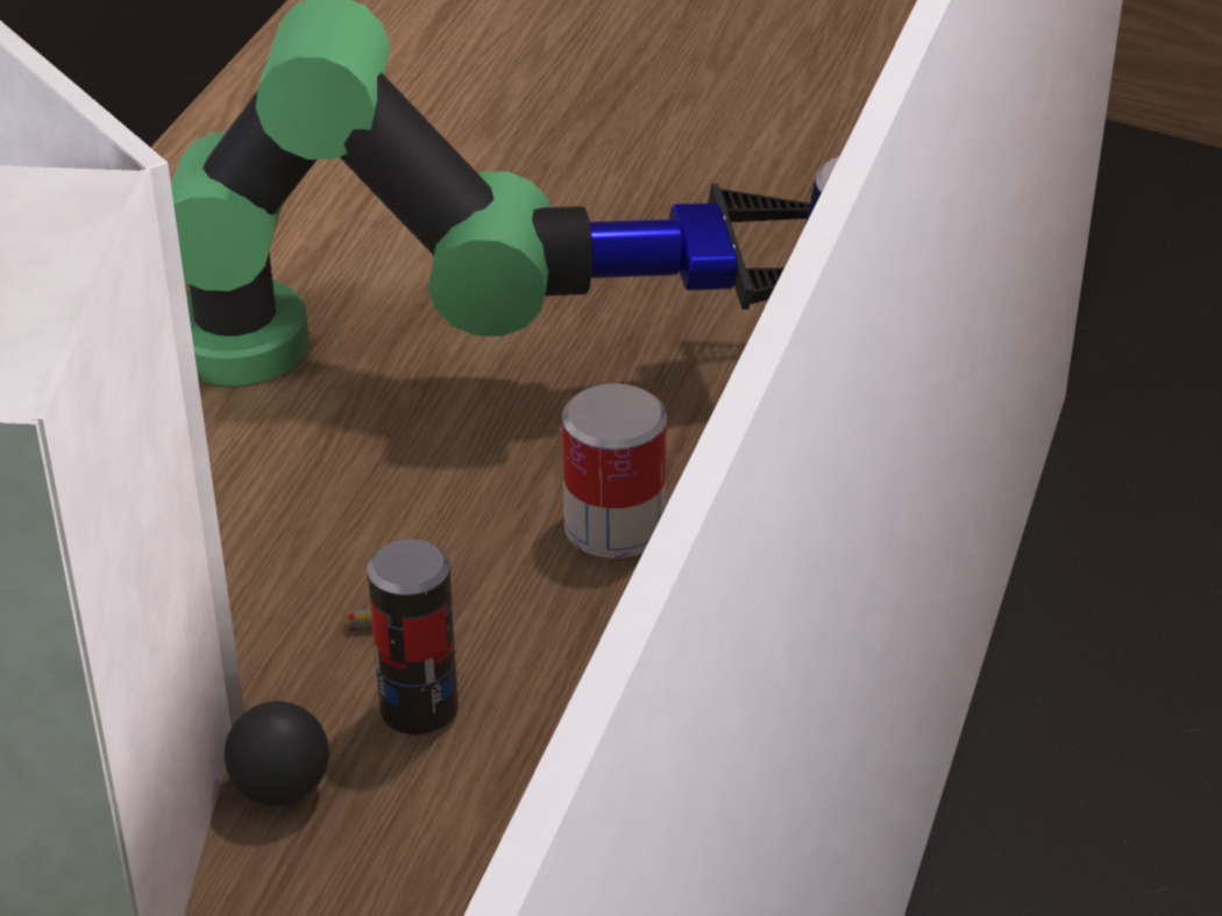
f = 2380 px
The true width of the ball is 7 cm.
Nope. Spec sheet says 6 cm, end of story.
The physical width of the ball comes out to 6 cm.
